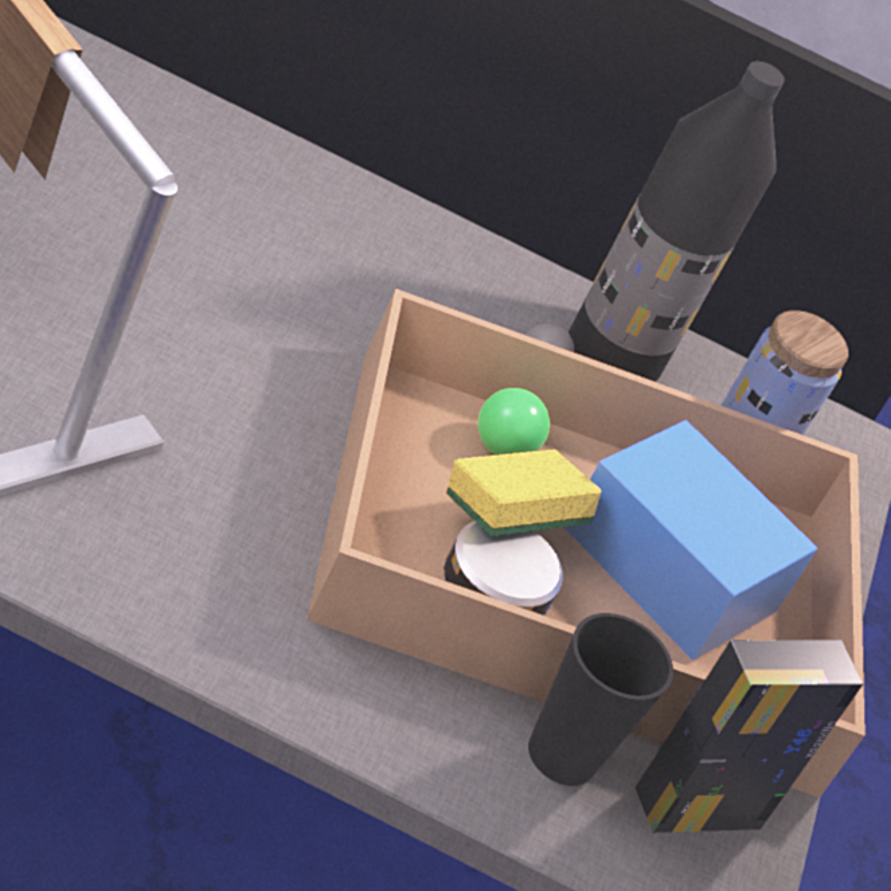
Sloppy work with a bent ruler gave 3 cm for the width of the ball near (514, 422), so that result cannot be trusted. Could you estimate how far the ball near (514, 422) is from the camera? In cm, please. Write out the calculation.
Actual span ≈ 5.5 cm
Endpoints: (479, 421), (548, 421)
Span in pixels = 548 - 479 = 69 px
Focal length ≈ 2490 px
Depth = focal length * actual span / span in pixels = 2490 * 5.5 / 69 = 198.5 cm
